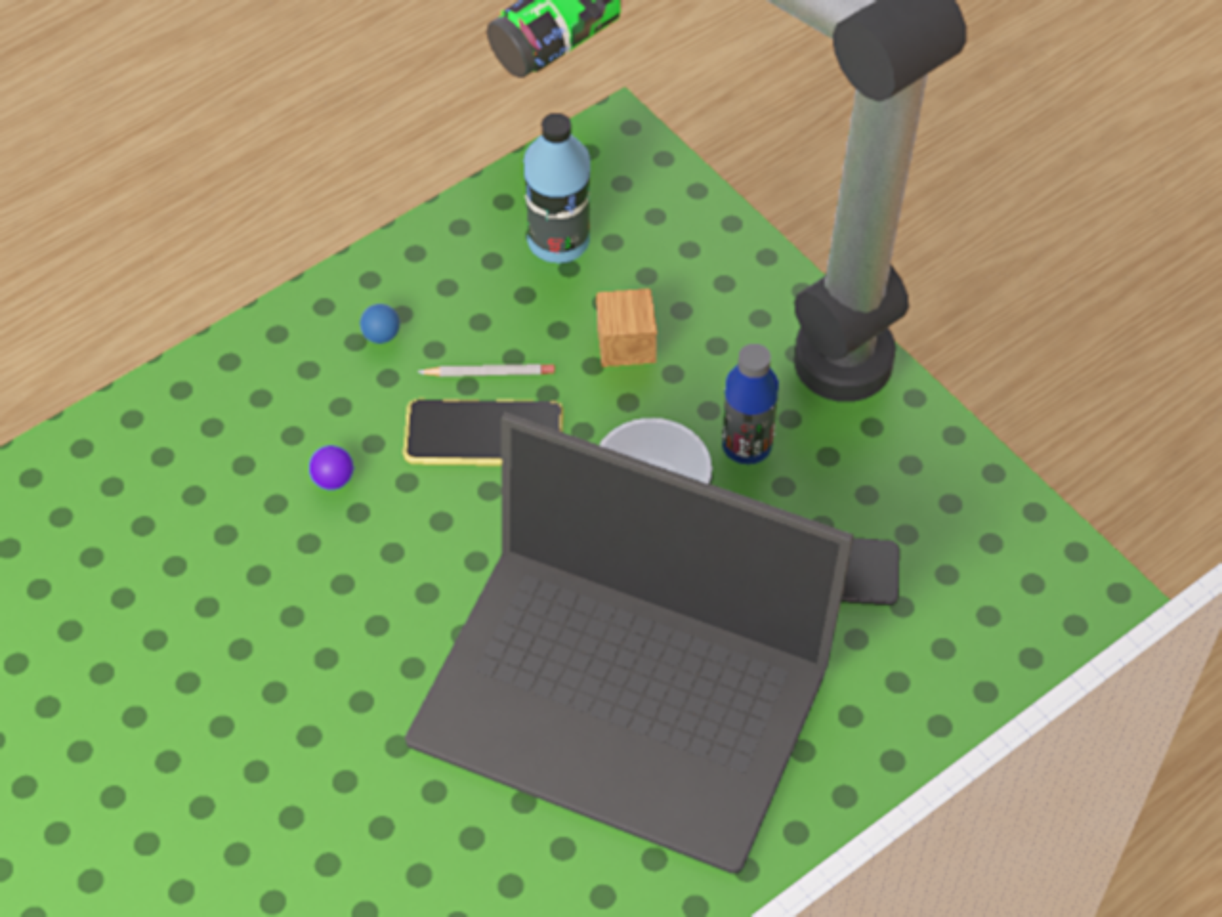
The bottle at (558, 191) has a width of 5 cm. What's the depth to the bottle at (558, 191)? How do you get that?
Physical size = 5.0 cm, as given
Opposite edges: (526, 187), (589, 187)
Apparent size = 589 - 526 = 63 px
Focal length ≈ 2320 px
Distance = focal length × physical size / apparent size = 2320 × 5.0 / 63 = 184.1 cm
